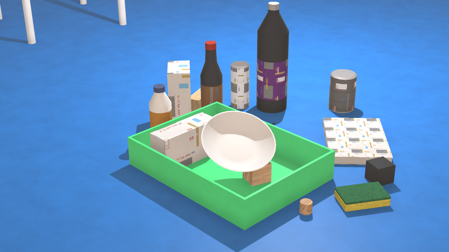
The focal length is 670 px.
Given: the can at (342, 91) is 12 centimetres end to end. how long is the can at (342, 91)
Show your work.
Physical span = 12.0 cm (from the question)
There's nothing to calculate: the length is 12.0 cm.
